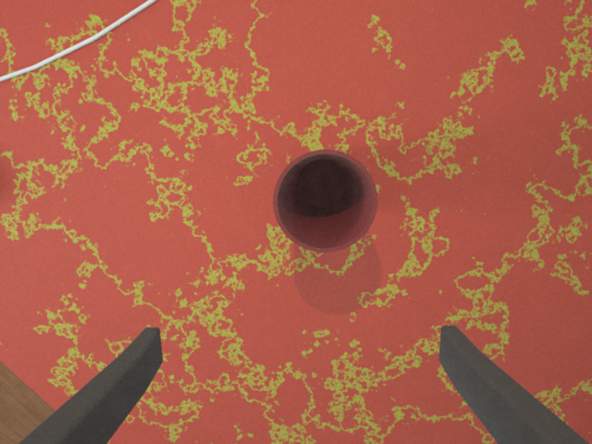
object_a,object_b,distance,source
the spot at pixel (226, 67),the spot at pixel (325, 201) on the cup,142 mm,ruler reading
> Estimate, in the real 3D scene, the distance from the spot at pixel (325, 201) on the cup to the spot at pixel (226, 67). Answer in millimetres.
142
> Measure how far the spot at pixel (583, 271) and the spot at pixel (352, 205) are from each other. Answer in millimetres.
231
